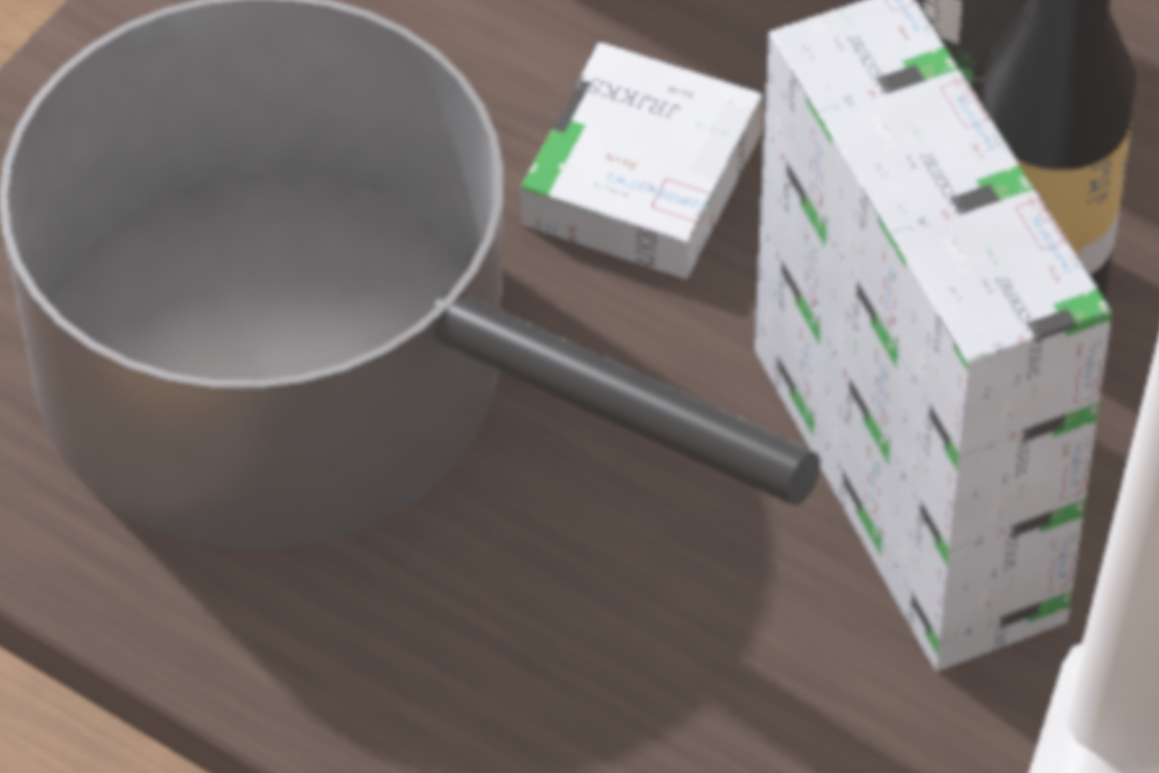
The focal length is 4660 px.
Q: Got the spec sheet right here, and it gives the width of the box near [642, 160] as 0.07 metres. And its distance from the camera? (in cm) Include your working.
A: Actual span ≈ 7.0 cm (given)
Endpoints: (554, 130), (729, 188)
Span in the image = √((729 − 554)² + (188 − 130)²) = 184 px
Depth = focal length × actual span ÷ span in the image = 4660 × 7.0 ÷ 184 = 177.3 cm
